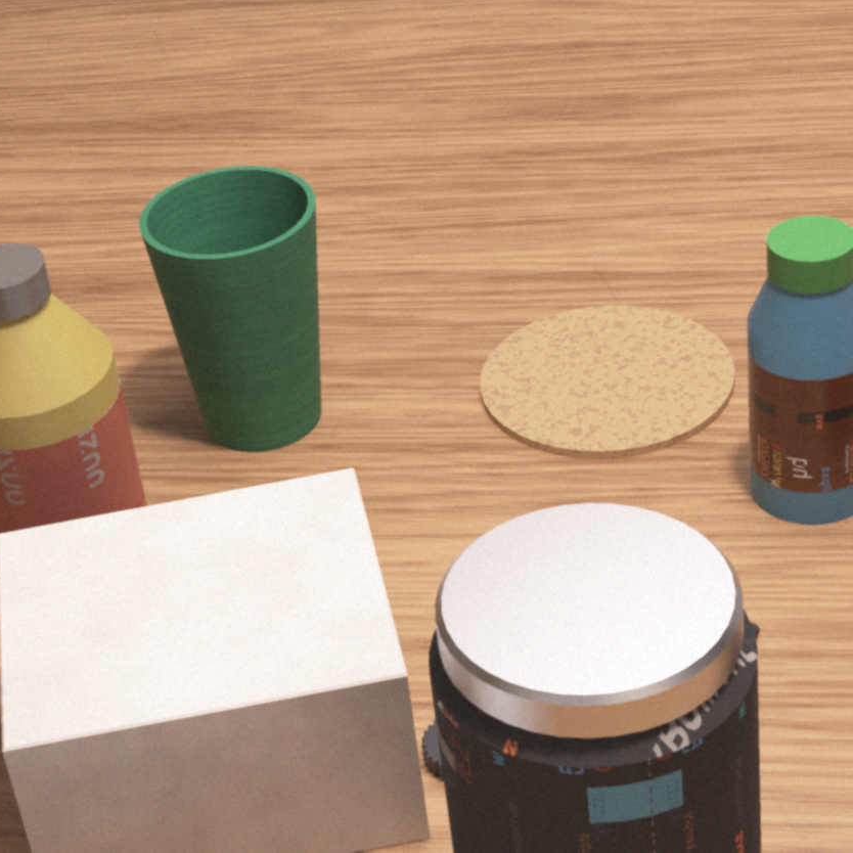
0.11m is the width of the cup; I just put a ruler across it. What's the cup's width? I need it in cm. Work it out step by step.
True size: about 11.0 cm (your figure)
There's nothing to calculate: the width is 11.0 cm.
